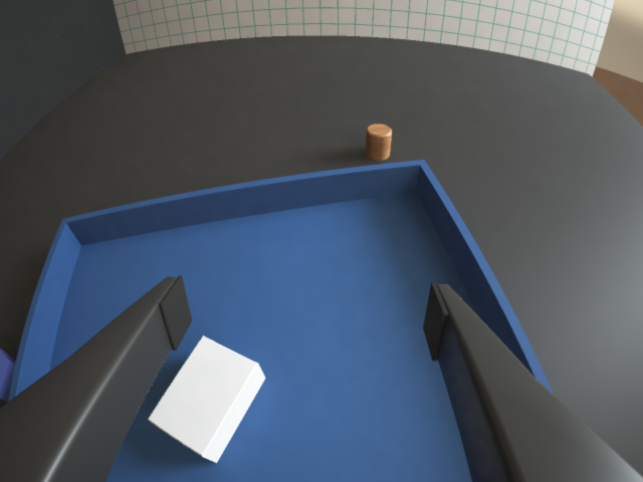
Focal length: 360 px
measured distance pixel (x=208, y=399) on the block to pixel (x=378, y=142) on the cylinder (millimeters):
259
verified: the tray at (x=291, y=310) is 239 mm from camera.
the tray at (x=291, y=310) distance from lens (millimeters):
239
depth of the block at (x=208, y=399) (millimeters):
174
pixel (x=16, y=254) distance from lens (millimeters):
289
